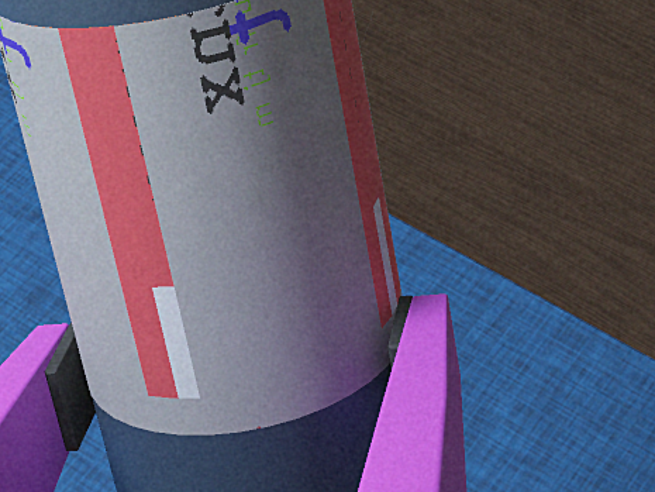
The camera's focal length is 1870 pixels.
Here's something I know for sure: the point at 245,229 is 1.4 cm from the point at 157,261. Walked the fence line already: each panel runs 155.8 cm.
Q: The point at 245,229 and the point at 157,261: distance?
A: 1.4 cm
